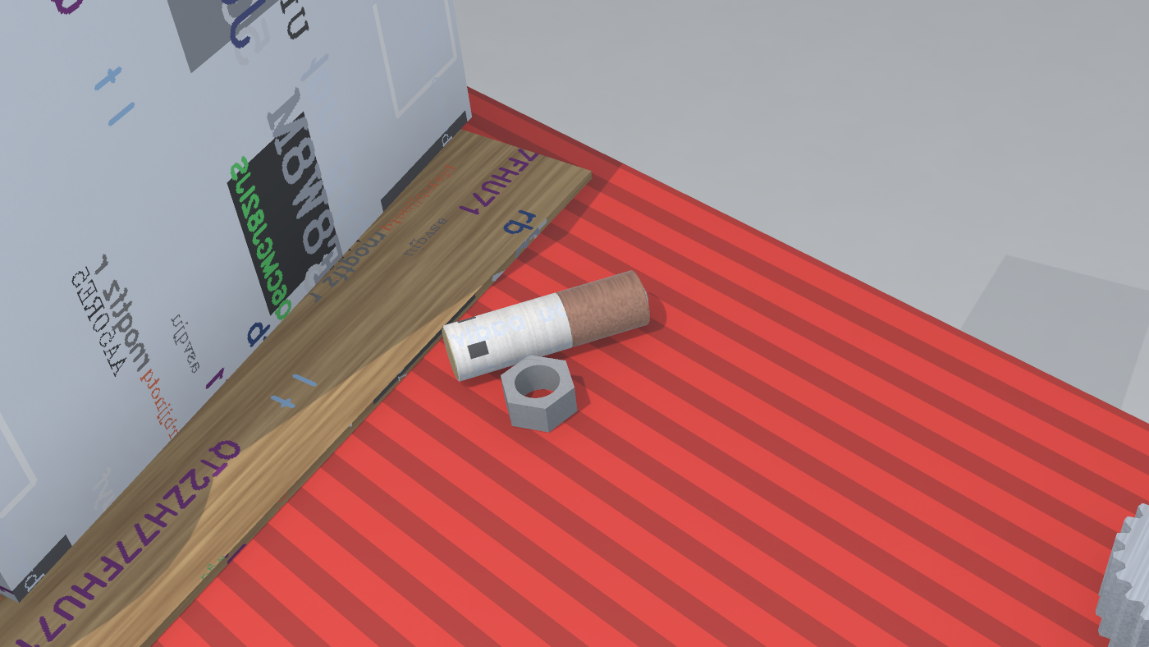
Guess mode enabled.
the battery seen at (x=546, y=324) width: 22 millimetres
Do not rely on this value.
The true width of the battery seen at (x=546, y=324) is 14 millimetres.
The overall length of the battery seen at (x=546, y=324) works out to 51 millimetres.
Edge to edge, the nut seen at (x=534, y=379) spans 16 millimetres.
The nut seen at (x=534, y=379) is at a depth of 335 millimetres.
